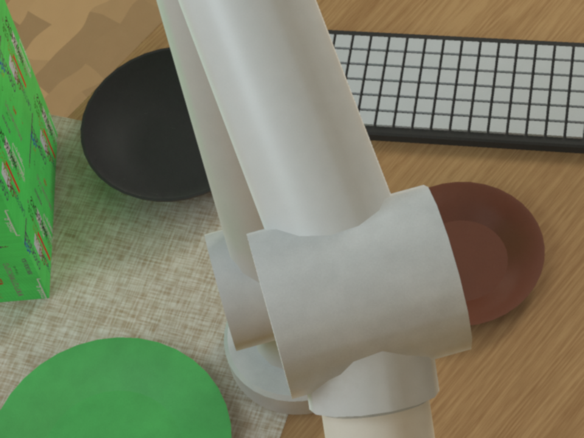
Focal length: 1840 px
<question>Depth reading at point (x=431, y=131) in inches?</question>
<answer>72.6</answer>
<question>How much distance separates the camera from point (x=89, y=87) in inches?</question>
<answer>107.3</answer>
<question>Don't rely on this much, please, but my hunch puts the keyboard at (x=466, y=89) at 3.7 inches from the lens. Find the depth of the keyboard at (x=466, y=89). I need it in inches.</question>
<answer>73.3</answer>
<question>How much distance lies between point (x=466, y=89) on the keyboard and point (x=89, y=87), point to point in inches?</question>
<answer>38.9</answer>
